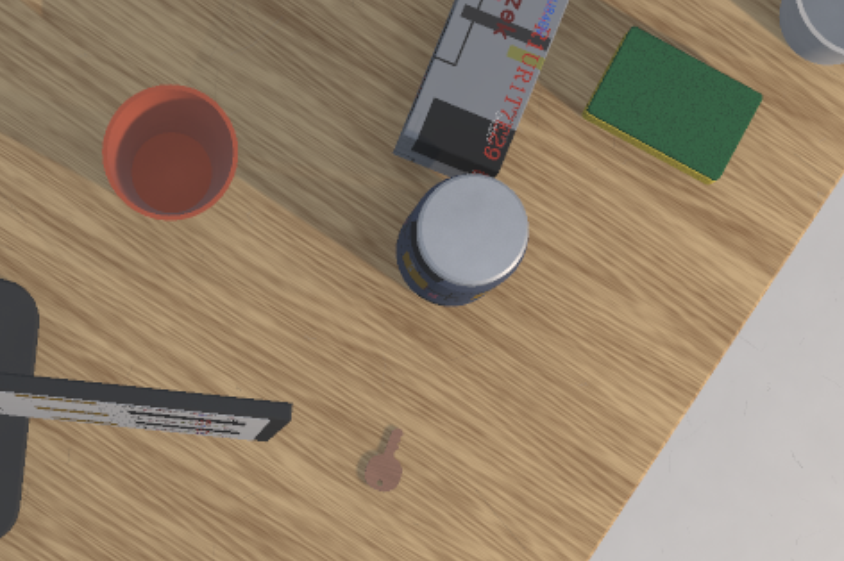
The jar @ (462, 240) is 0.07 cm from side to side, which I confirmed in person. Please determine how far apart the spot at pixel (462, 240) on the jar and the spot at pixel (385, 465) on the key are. about 0.18 m
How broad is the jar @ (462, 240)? Roughly 0.07 m. The 0.07 cm figure must have the wrong number or unit.
